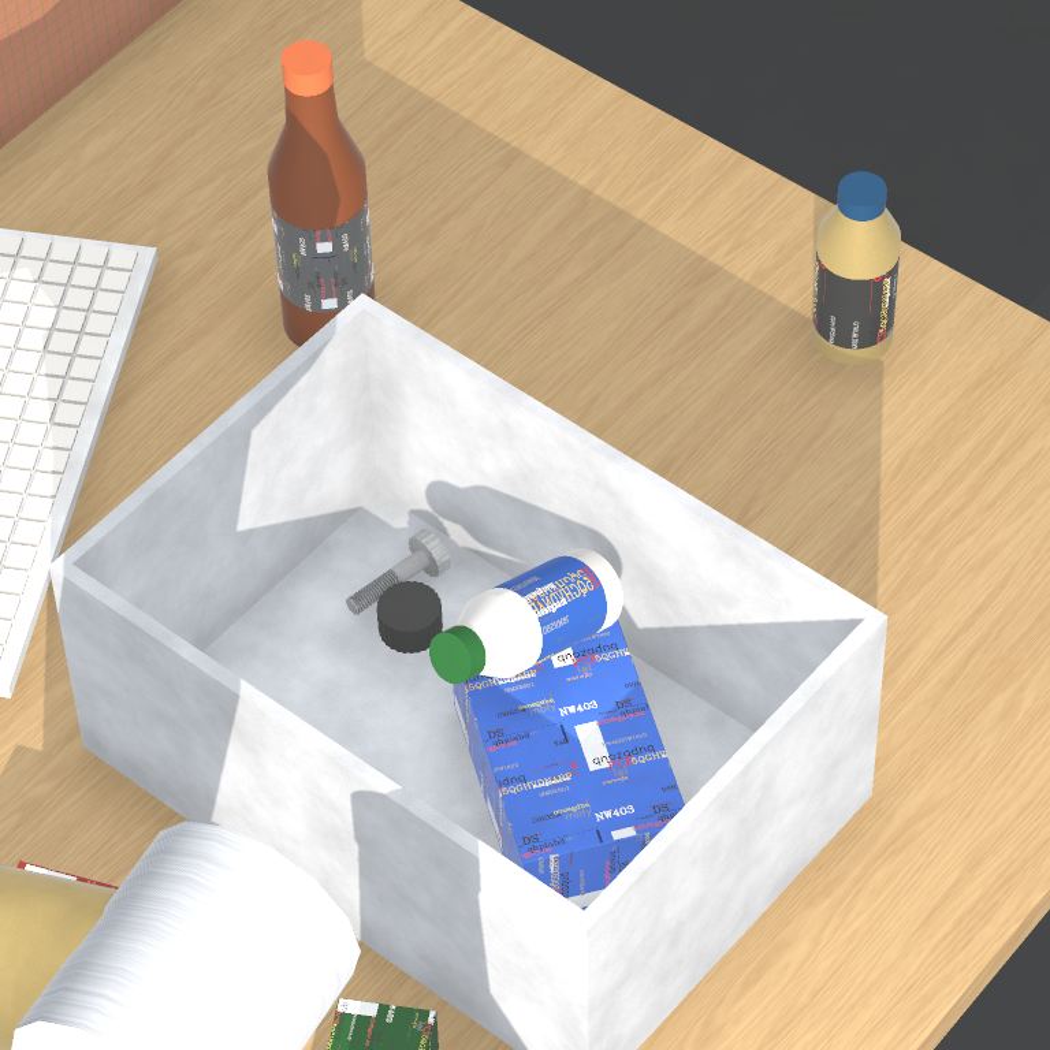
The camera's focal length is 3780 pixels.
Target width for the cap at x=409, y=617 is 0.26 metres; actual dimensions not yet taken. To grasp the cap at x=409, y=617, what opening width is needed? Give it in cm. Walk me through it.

Depth ~ 223.8 cm
Edges: (377, 620), (440, 614)
Size in the image = sqrt((440 - 377)**2 + (620 - 614)**2) = 63 px
Physical size = depth * size in the image / focal length = 223.8 * 63 / 3780 = 3.7 cm
